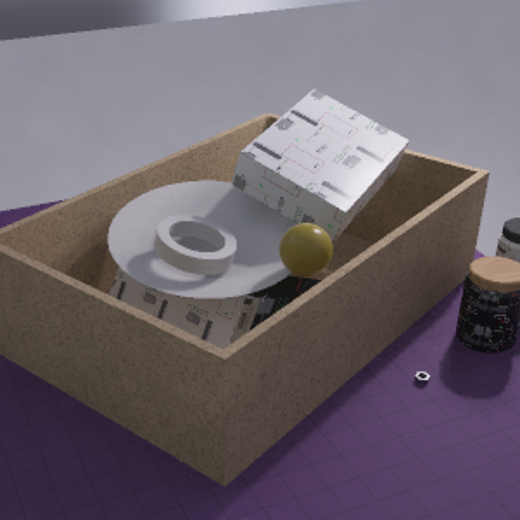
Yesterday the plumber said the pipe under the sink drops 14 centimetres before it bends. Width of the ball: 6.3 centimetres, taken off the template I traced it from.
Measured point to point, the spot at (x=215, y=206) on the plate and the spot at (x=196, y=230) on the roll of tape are 8.8 centimetres apart.
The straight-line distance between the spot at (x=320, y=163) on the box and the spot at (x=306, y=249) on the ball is 18.9 centimetres.
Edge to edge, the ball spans 6.3 centimetres.
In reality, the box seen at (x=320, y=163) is 17.3 centimetres wide.
